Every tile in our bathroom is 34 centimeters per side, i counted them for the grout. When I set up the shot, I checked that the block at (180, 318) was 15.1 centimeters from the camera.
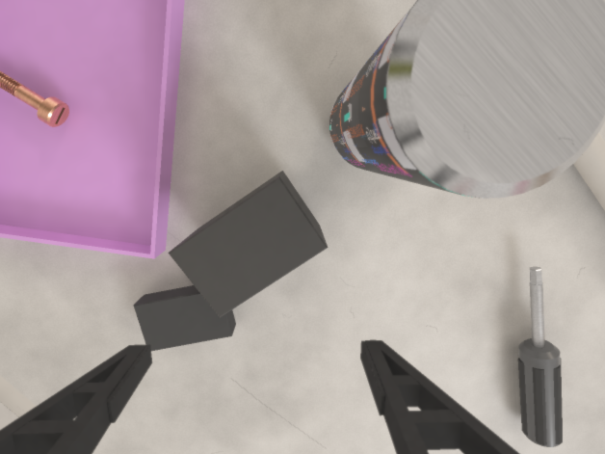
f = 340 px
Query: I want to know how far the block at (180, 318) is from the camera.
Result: 15.1 centimeters
